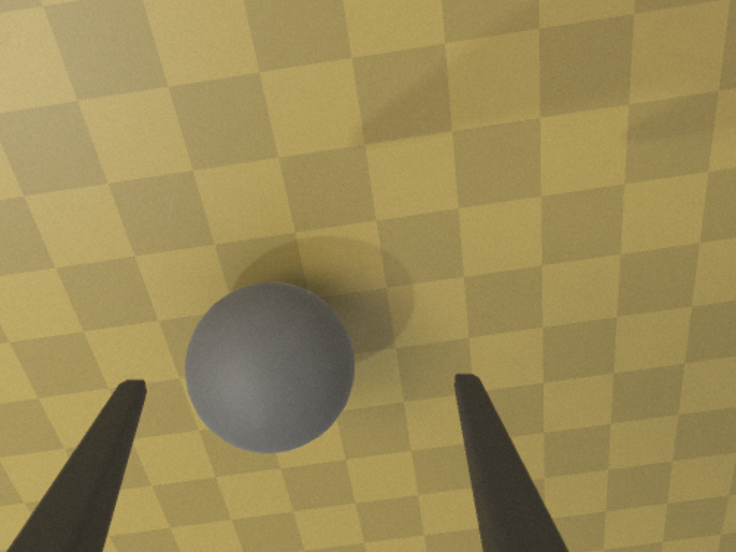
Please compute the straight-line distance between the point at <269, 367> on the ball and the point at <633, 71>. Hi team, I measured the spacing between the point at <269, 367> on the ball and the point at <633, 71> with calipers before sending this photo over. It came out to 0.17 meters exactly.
0.17 meters.
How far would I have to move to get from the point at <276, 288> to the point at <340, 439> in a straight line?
Approx. 0.114 meters.
